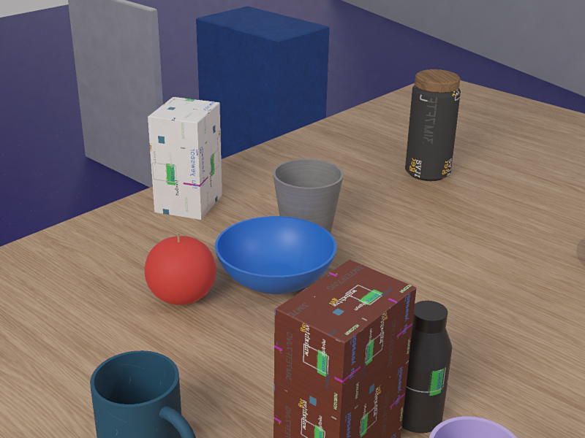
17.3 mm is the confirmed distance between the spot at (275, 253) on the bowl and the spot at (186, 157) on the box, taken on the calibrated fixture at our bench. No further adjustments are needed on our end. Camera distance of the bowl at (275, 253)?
97.3 centimeters
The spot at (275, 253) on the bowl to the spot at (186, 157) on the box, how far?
17.3 mm can't be right. It looks like about 17.3 centimeters.
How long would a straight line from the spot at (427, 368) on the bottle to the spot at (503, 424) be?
10.7 centimeters
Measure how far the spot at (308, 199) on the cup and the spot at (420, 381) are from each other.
32.8 centimeters
